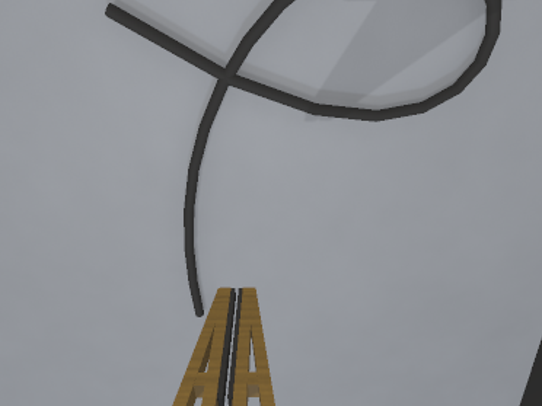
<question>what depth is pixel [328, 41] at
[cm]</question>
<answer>13 cm</answer>
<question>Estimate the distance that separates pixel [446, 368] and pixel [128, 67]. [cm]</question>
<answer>29 cm</answer>
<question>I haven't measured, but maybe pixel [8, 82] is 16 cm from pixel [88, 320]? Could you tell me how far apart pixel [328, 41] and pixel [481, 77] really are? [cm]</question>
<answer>7 cm</answer>
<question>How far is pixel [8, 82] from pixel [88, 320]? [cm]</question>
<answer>15 cm</answer>
